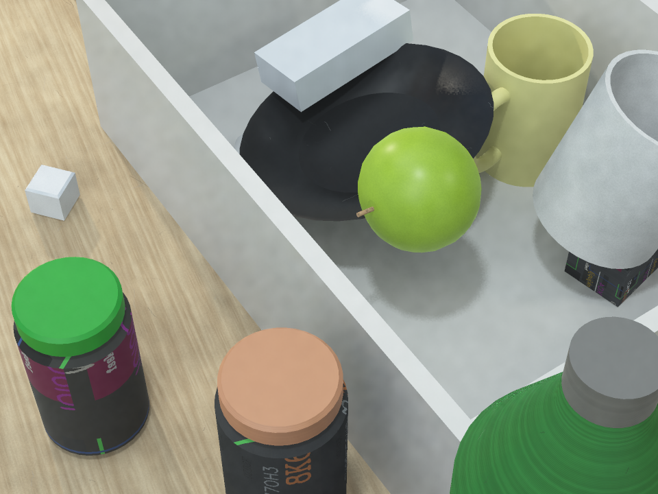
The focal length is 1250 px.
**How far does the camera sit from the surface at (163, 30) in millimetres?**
836

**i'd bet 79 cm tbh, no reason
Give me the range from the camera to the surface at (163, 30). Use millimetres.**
836

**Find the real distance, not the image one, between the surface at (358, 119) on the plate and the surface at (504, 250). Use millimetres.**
127

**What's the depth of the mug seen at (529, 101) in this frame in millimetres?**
777

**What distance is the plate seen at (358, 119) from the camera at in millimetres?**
809

